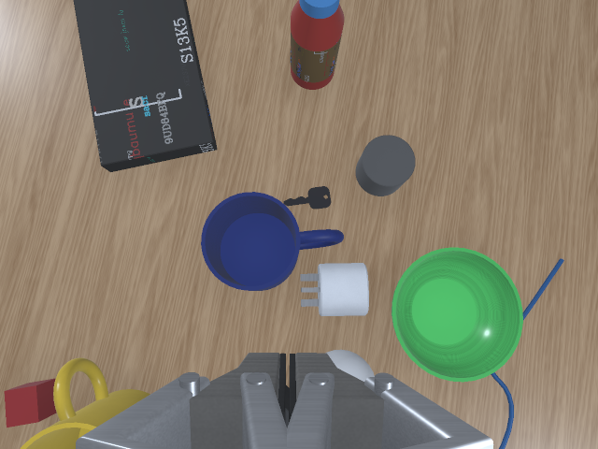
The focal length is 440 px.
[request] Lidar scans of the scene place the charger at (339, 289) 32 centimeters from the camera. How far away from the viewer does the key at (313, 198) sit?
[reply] That's 36.2 centimeters.
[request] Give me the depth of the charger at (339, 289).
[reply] Based on your figure, 32 centimeters.
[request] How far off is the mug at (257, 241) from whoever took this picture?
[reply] 35.4 centimeters.
